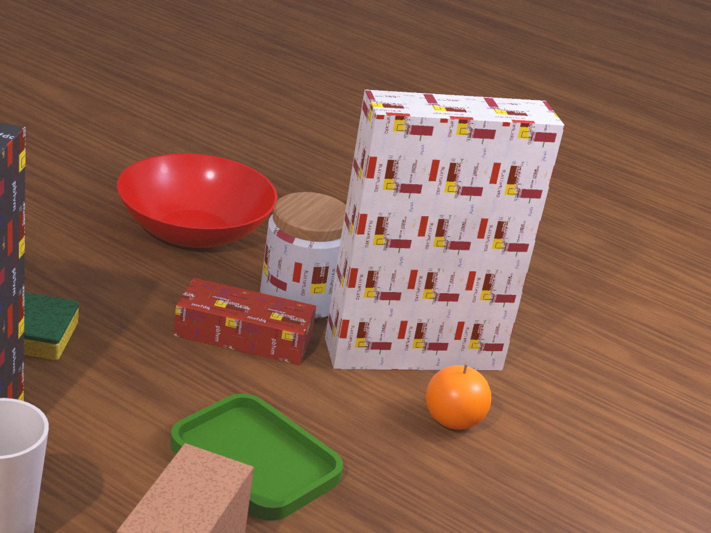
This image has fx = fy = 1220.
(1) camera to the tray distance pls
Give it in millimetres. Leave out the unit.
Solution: 1086
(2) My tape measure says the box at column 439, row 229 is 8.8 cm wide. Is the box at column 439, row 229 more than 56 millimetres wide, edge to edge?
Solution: yep
